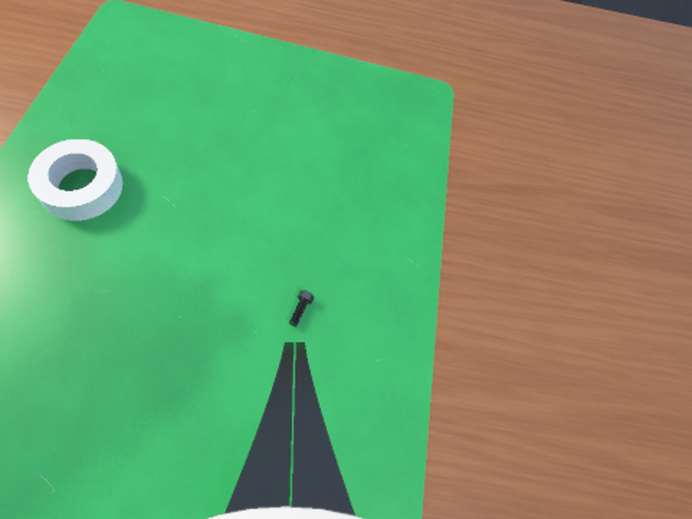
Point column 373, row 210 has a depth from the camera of 14 in.
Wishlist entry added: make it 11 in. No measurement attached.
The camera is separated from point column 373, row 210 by 14 in.
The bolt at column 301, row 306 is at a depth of 12 in.
